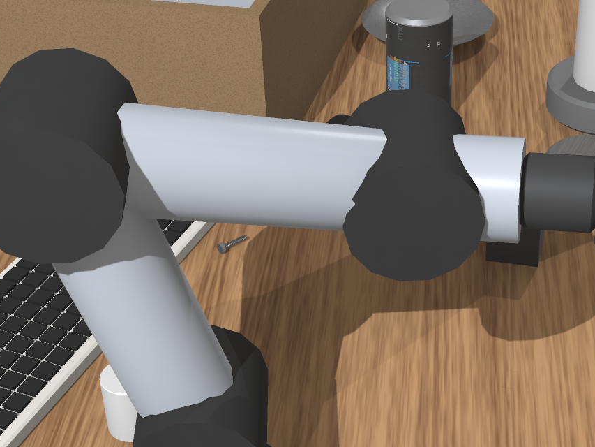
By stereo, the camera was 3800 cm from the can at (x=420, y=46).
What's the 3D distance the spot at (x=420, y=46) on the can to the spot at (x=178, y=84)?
I get 23.5 cm.
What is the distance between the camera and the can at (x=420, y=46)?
It looks closer to 123.1 cm, so I'd double-check that 3800 cm.
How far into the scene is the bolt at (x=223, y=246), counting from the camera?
112.6 cm.
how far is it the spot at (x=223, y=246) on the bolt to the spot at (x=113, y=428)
Roughly 23.7 cm.
